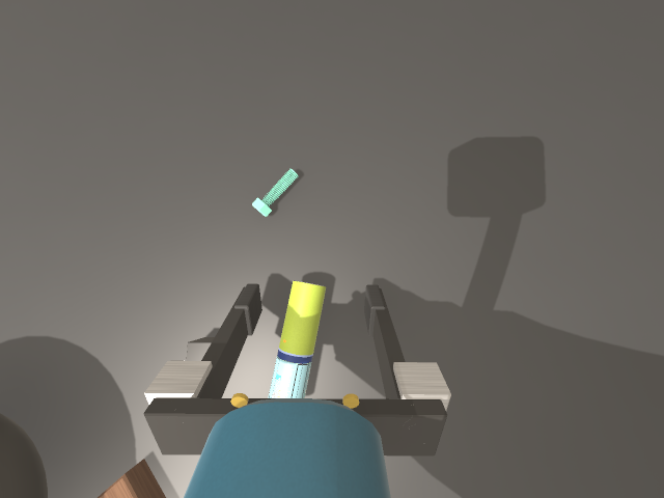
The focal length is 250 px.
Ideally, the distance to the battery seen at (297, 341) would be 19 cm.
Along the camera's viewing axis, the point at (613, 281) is 15.1 cm out.
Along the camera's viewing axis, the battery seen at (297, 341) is 14.1 cm out.
